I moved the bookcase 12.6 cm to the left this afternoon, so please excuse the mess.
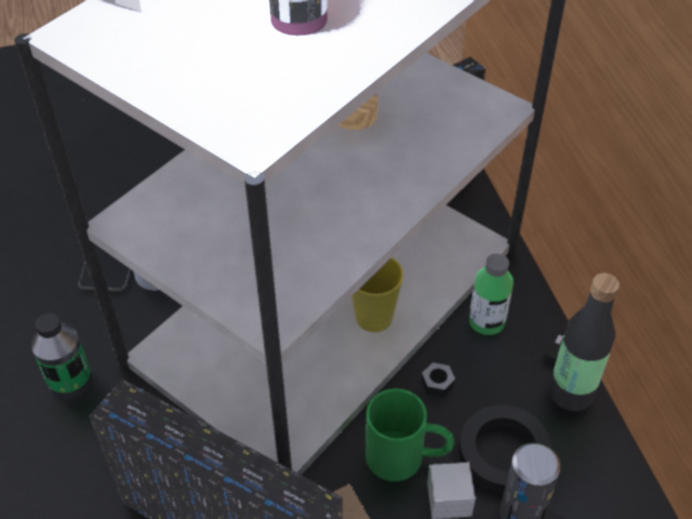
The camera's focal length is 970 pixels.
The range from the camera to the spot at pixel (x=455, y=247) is 144.6 cm.
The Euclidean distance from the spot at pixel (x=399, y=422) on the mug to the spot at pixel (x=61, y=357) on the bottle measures 43.9 cm.
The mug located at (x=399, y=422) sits 123.8 cm from the camera.
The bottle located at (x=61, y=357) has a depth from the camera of 122.9 cm.
